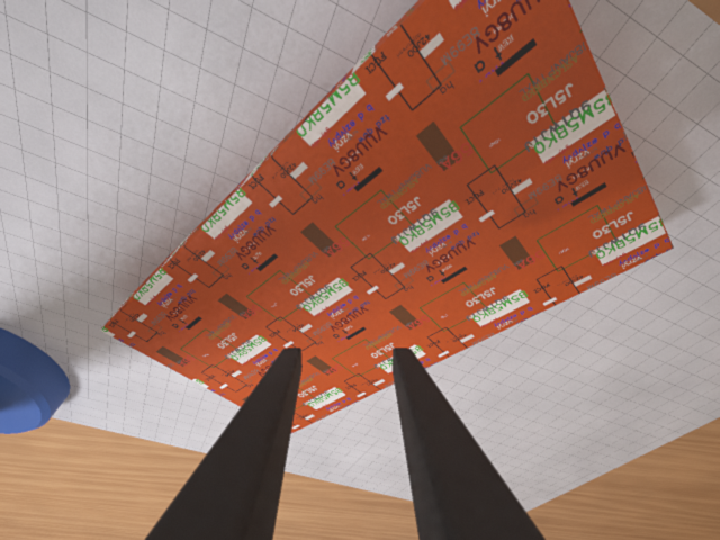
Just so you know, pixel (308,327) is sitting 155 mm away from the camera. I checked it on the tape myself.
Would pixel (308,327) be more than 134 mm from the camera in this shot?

Yes.

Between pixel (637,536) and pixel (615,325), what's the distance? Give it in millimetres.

336 mm.

